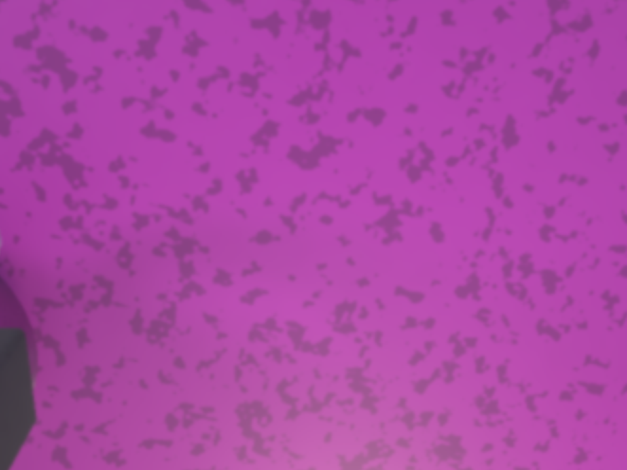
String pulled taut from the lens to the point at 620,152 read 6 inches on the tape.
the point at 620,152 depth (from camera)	6 inches.
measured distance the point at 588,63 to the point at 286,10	2 inches.
